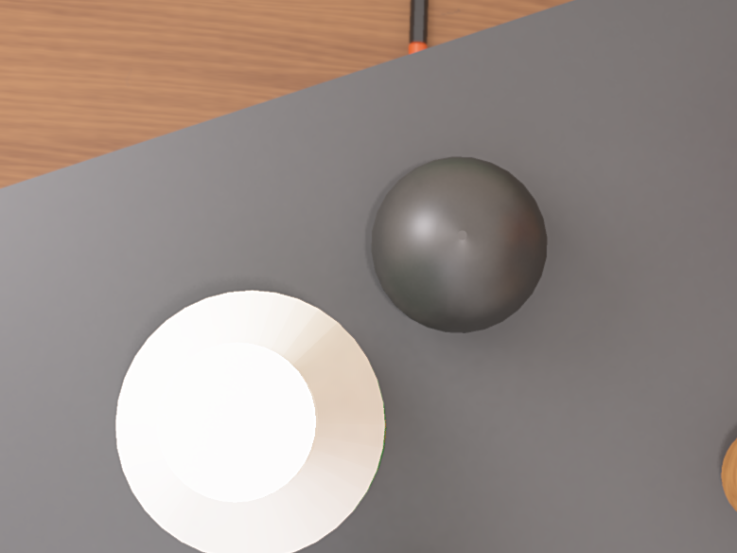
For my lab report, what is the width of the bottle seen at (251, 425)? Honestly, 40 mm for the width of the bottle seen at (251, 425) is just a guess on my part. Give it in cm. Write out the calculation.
Depth ≈ 39.6 cm
Endpoints: (155, 520), (344, 330)
Apparent span = √((344 - 155)² + (520 - 330)²) = 268 px
Focal length ≈ 1920 px
Real span = depth · apparent span / focal length = 39.6 · 268 / 1920 = 5.5 cm
